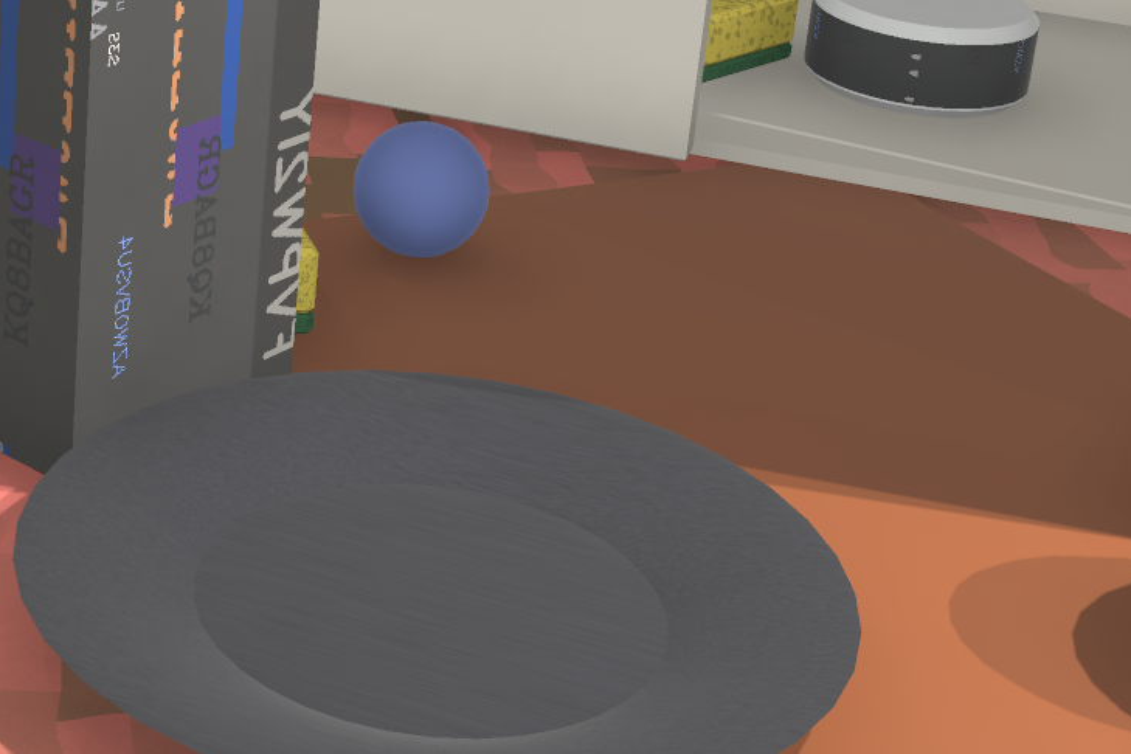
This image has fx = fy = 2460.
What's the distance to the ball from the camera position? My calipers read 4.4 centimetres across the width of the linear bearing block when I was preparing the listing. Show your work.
Actual span ~ 4.2 cm
Endpoints: (373, 141), (468, 237)
Span in the image = sqrt((468 - 373)**2 + (237 - 141)**2) = 135 px
Depth = focal length * actual span / span in the image = 2460 * 4.2 / 135 = 76.5 cm
